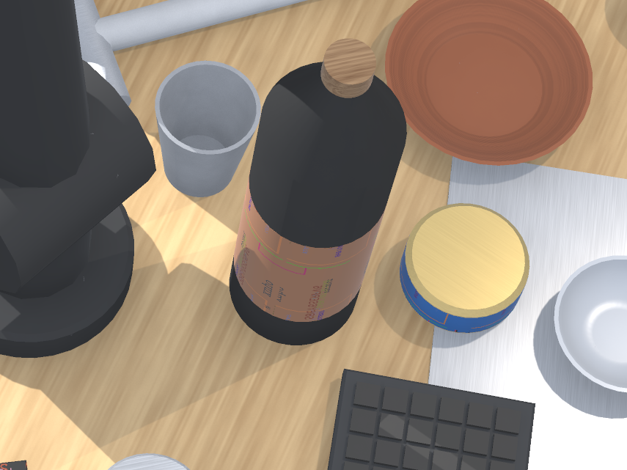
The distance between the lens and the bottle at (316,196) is 146 cm.
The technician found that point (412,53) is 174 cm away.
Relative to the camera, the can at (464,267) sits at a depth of 165 cm.
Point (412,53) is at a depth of 174 cm.
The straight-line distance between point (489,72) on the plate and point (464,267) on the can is 17 cm.
